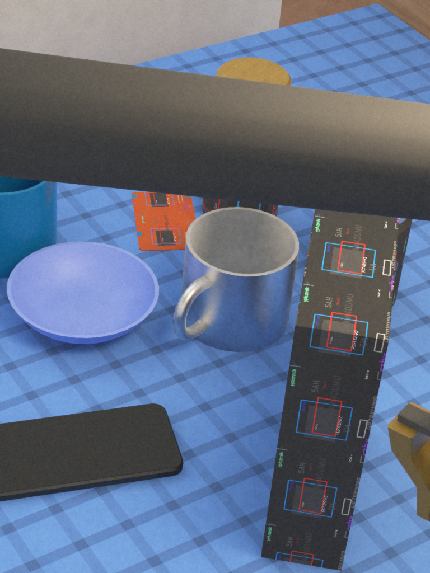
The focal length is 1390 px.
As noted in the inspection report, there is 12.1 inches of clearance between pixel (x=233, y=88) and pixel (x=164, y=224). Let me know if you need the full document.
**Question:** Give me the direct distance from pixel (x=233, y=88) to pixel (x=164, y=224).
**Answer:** 12.1 inches

